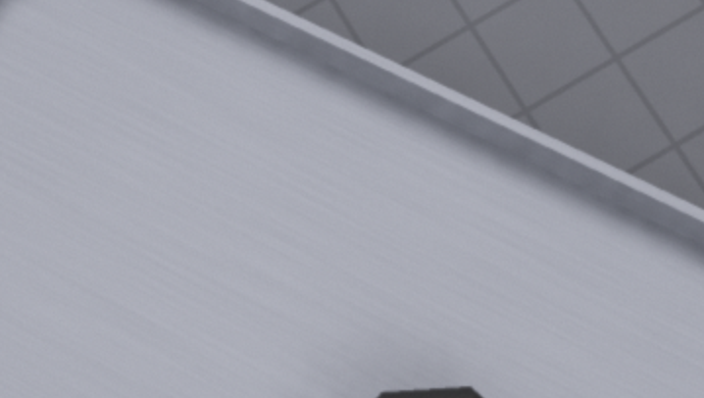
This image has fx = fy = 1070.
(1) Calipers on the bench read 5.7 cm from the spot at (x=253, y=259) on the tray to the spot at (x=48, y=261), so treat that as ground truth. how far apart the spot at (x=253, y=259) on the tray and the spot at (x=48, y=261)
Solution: 5.7 cm.
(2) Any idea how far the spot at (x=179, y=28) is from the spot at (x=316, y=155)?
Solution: 5.4 cm.
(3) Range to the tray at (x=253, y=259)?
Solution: 28.9 cm.
